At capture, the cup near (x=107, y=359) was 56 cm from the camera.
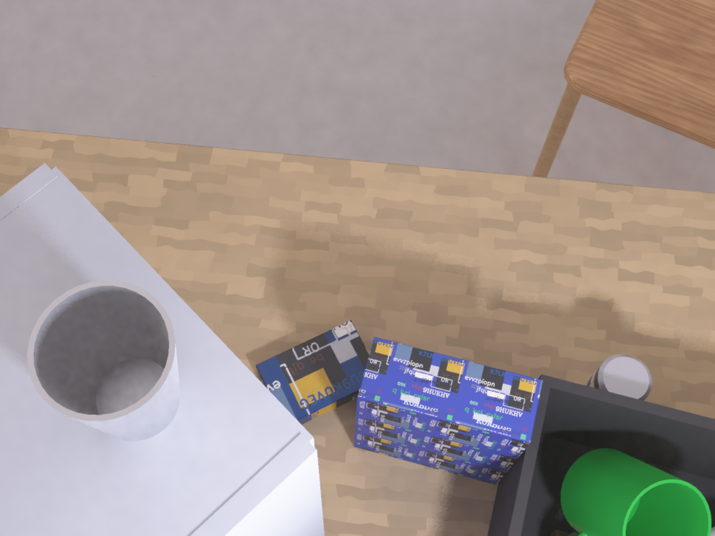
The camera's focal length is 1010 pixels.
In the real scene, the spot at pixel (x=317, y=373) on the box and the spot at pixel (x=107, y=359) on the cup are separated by 55.5 cm, point to point.
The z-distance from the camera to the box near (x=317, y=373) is 110.3 cm.
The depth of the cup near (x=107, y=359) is 56 cm.
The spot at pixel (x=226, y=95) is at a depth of 213.4 cm.
